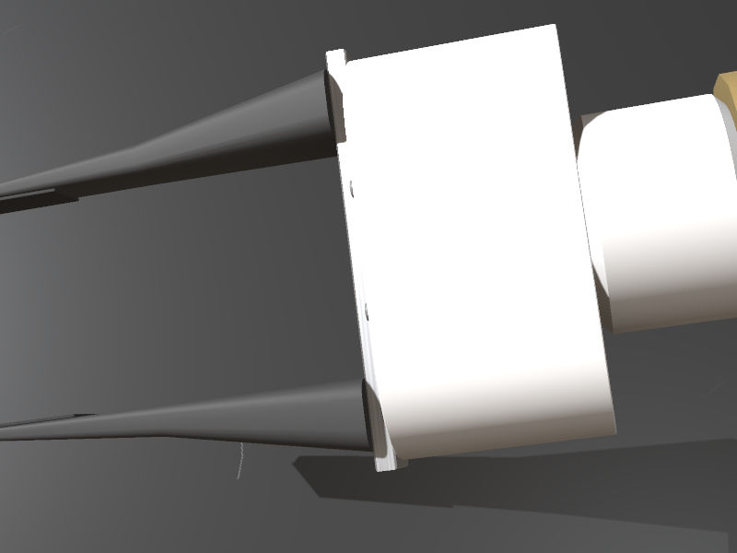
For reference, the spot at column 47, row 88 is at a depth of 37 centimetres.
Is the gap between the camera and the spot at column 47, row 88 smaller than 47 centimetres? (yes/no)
yes

